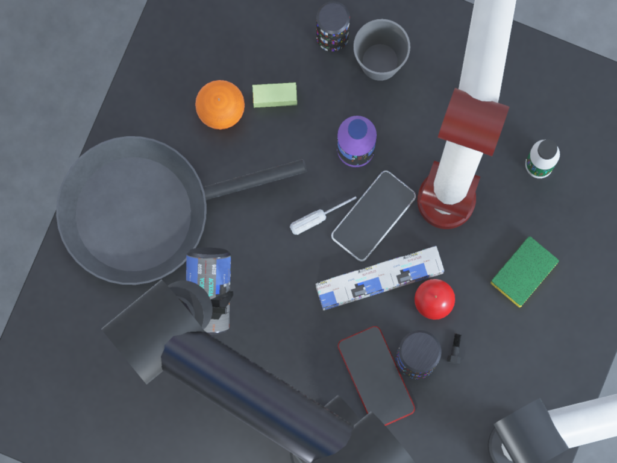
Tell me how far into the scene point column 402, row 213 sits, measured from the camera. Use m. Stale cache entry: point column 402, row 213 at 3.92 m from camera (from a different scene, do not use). 3.77
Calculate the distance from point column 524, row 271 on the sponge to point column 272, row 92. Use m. 0.5
